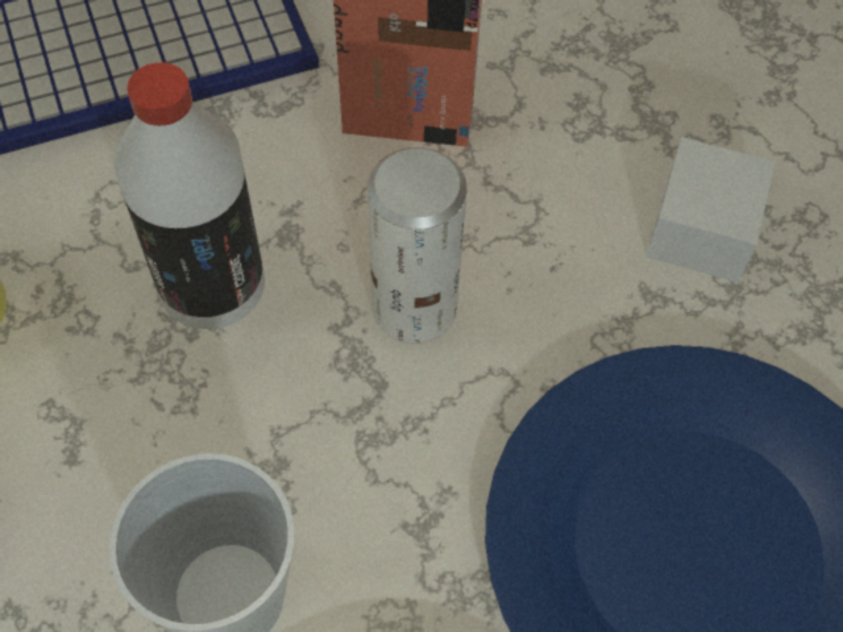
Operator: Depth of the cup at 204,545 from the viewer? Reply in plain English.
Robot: It's 634 mm away.
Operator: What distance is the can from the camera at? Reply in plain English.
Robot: Somewhere near 608 mm.
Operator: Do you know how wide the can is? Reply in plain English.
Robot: I'd estimate 50 mm.
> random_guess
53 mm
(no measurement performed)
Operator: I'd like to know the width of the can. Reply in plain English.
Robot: Looks like 50 mm.
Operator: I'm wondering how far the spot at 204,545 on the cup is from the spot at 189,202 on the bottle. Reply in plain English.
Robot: I get 189 mm.
